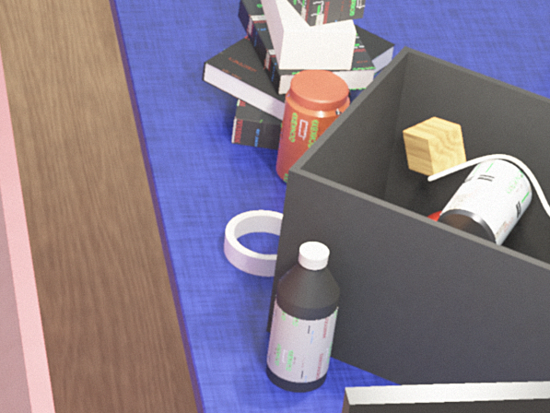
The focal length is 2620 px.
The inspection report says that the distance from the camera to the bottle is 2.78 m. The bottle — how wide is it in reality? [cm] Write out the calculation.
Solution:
Distance from the camera ≈ 278.0 cm, as given
Endpoints: (273, 313), (334, 321)
Span in pixels = √((334 − 273)² + (321 − 313)²) = 62 px
Physical span = distance from the camera × span in pixels ÷ focal length = 278.0 × 62 ÷ 2620 = 6.6 cm
